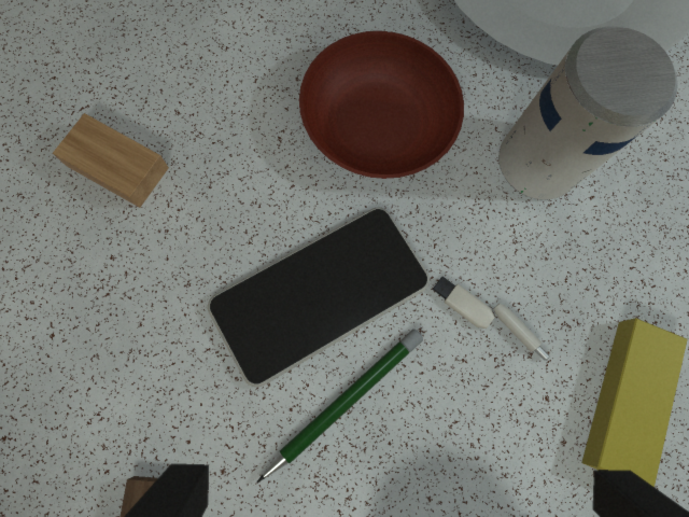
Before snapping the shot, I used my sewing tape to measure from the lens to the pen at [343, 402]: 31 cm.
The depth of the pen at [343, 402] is 31 cm.
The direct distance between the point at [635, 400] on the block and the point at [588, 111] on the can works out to 17.6 cm.
